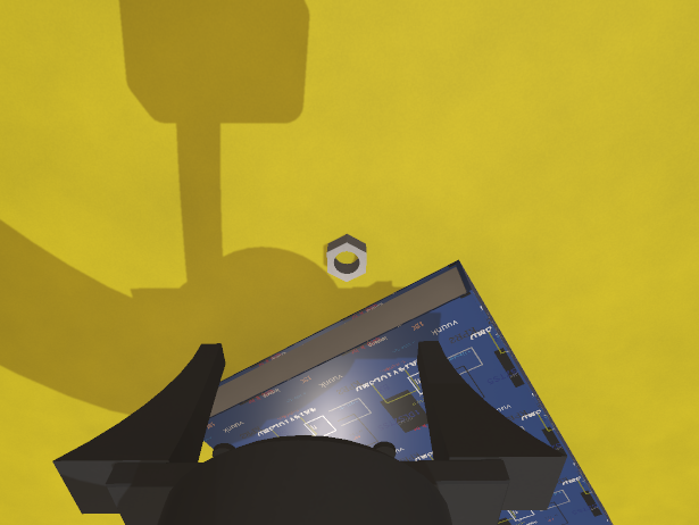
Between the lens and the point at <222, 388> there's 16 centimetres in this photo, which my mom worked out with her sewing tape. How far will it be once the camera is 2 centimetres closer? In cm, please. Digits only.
14
